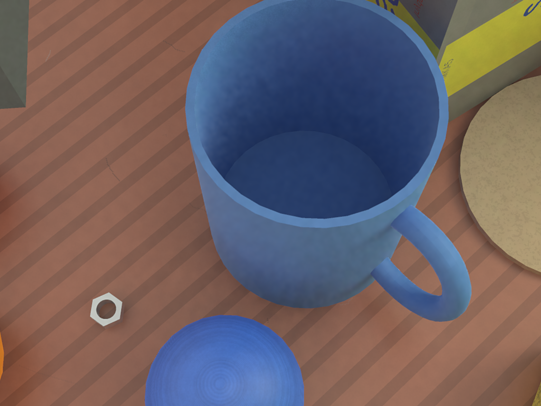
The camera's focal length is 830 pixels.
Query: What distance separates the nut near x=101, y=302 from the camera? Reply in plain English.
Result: Estimated at 360 millimetres.
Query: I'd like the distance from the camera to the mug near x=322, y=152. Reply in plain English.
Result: Roughly 384 millimetres.
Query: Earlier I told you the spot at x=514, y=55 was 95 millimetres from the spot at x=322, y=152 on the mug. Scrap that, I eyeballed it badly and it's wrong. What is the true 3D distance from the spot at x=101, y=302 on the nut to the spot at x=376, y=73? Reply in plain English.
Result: Just about 152 millimetres.
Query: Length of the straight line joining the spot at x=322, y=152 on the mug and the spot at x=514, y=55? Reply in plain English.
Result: About 94 millimetres apart.
